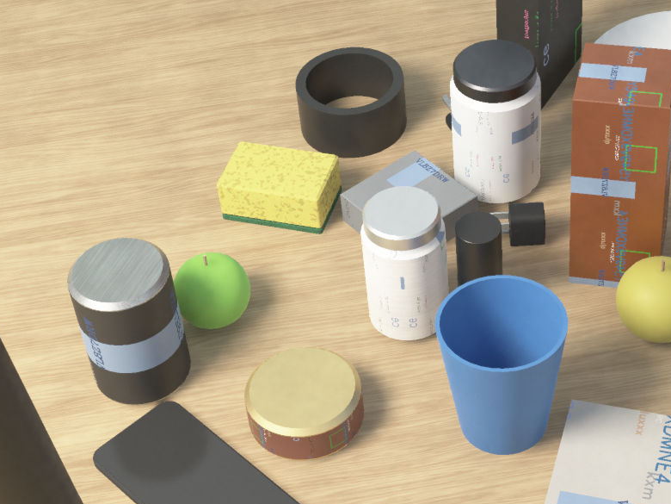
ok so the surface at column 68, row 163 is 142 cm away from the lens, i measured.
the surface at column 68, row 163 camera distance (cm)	142
